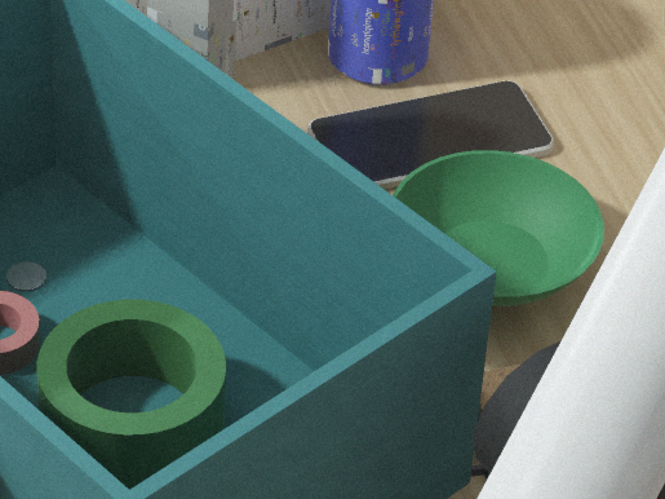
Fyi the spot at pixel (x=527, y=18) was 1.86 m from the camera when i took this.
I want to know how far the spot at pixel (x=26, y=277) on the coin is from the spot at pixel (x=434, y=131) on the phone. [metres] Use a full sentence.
The segment joining the spot at pixel (x=26, y=277) on the coin and the spot at pixel (x=434, y=131) on the phone has a length of 0.3 m.
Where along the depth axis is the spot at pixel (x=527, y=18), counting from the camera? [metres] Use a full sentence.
The camera sees the spot at pixel (x=527, y=18) at a depth of 1.86 m.
